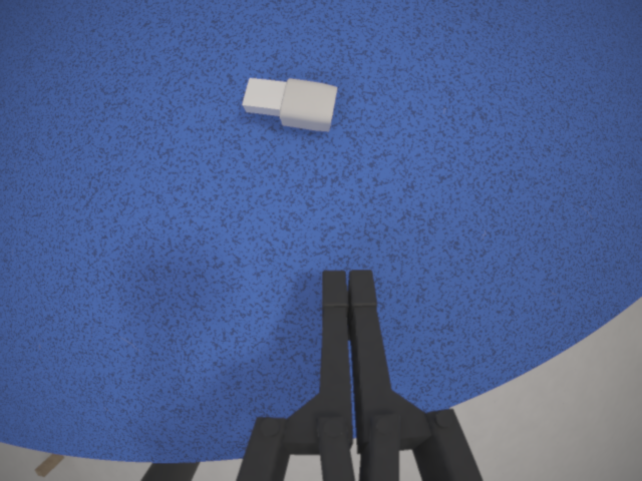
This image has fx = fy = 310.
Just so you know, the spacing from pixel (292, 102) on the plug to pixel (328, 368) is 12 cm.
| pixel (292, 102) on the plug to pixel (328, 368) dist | 12 cm |
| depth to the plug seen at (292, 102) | 14 cm |
